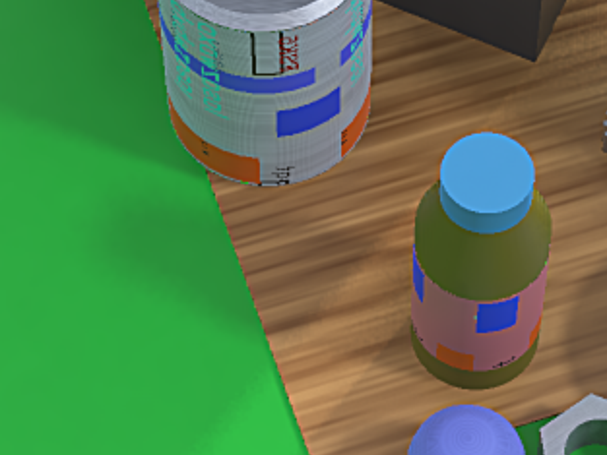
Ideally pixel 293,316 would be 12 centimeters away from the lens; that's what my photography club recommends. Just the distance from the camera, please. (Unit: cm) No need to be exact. The depth is 105 centimeters.
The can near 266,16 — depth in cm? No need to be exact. Approximately 98 centimeters.
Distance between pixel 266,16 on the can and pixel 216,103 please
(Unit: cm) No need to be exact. Straight line: 6 centimeters.
